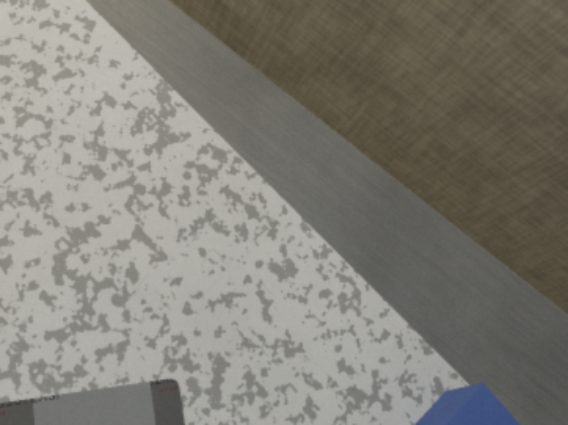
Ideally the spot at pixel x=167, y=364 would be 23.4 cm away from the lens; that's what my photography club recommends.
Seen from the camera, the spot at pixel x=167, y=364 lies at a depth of 30.8 cm.
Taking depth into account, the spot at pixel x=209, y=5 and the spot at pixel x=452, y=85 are 29.6 cm apart.
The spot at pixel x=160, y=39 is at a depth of 35 cm.
